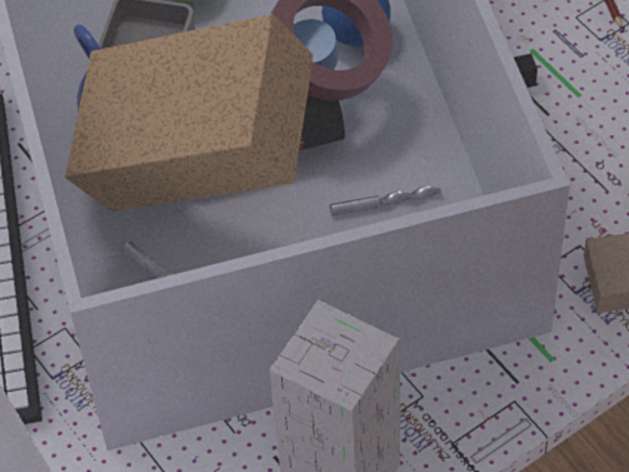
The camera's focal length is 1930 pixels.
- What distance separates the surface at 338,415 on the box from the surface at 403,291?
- 0.5 ft.
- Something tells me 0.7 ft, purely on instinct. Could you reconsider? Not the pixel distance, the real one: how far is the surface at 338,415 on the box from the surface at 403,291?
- 0.5 ft.
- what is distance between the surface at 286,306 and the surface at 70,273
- 0.6 ft.
